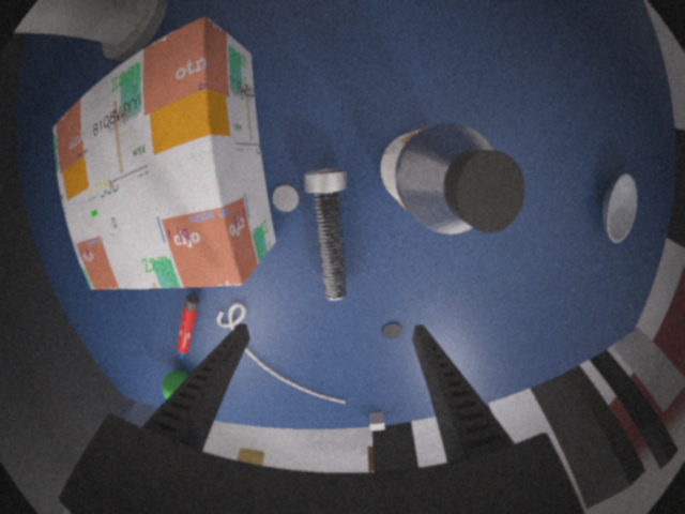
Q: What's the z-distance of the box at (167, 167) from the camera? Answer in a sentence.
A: Relative to the camera, the box at (167, 167) sits at a depth of 112 mm.
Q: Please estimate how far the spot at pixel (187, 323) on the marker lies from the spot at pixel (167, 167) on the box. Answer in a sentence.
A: Going straight from the spot at pixel (187, 323) on the marker to the spot at pixel (167, 167) on the box covers 196 mm.
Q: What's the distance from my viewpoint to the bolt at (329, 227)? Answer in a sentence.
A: Seen from the camera, the bolt at (329, 227) lies at a depth of 184 mm.
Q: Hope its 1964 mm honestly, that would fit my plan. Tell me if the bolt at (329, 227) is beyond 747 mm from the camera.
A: no
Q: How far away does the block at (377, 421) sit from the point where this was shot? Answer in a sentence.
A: The camera sees the block at (377, 421) at a depth of 302 mm.
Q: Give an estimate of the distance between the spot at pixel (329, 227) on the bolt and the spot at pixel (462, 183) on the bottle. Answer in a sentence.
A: A straight line from the spot at pixel (329, 227) on the bolt to the spot at pixel (462, 183) on the bottle would be 121 mm long.
